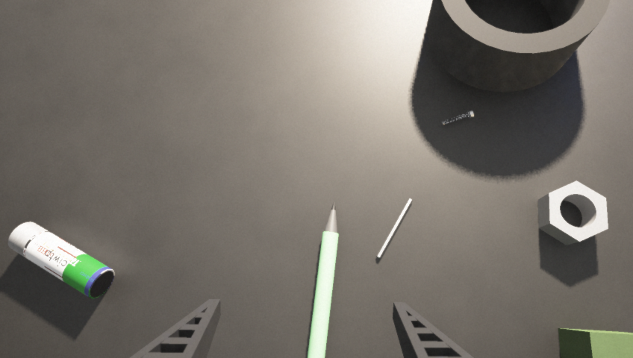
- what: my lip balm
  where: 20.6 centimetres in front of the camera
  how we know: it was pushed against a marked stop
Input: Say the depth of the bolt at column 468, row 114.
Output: In camera coordinates, the bolt at column 468, row 114 has a depth of 28.9 centimetres.
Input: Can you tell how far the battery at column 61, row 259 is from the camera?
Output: The distance between the lens and the battery at column 61, row 259 is 27.1 centimetres.
